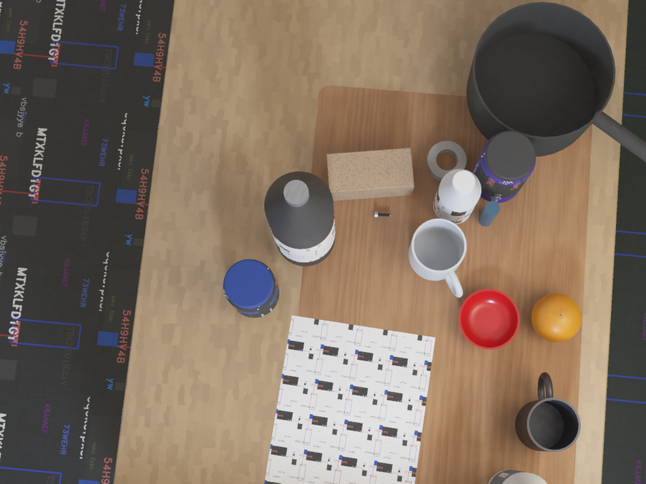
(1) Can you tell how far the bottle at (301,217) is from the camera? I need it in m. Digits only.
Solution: 1.41
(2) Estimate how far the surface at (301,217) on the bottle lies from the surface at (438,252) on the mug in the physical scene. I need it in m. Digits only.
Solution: 0.33
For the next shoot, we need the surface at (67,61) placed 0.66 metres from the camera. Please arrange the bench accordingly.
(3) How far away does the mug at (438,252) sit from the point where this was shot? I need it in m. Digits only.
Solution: 1.66
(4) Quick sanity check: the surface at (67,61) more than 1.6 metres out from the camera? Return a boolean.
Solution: True
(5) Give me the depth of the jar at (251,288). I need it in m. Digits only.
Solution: 1.55
